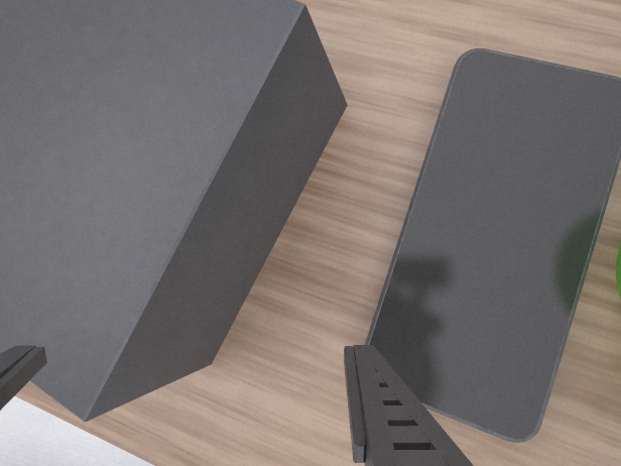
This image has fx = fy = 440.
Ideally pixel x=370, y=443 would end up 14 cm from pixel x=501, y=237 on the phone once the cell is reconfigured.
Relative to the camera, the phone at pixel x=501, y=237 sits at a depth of 18 cm.
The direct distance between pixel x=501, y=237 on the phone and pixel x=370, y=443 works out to 13 cm.
